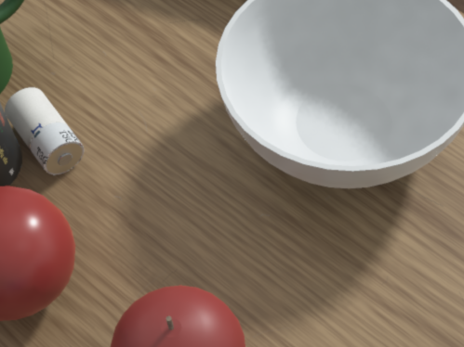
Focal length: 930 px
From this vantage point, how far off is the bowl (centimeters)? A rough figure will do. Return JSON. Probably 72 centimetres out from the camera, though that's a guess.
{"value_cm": 57}

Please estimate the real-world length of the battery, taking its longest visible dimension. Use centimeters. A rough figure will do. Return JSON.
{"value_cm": 6}

